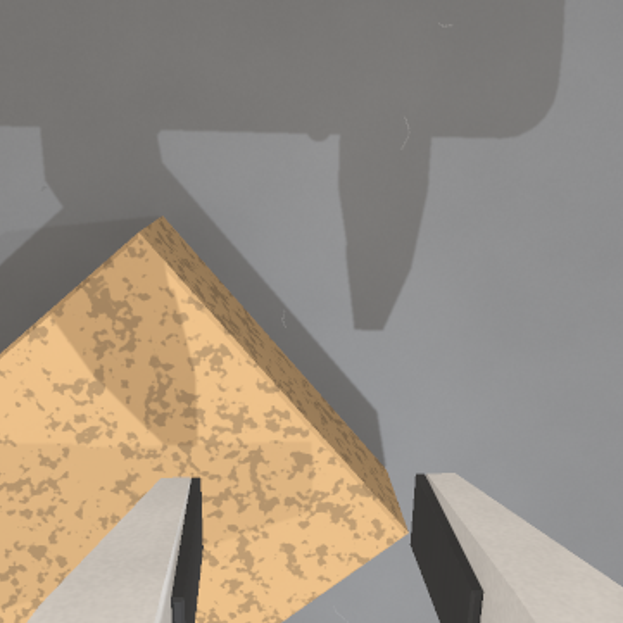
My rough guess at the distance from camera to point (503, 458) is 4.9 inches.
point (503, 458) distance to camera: 6.6 inches
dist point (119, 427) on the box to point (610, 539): 5.3 inches
